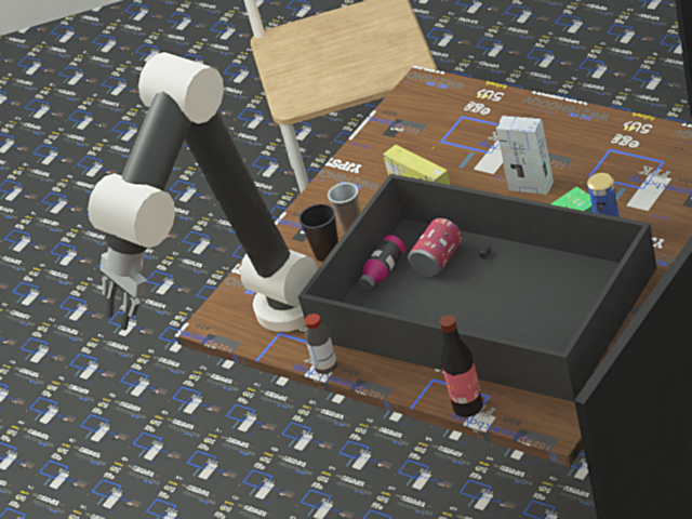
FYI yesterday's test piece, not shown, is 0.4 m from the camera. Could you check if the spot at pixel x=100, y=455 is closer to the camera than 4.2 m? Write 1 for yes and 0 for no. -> 0
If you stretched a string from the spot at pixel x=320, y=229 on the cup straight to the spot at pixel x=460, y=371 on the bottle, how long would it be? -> 0.6 m
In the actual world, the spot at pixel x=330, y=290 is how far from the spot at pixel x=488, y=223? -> 0.4 m
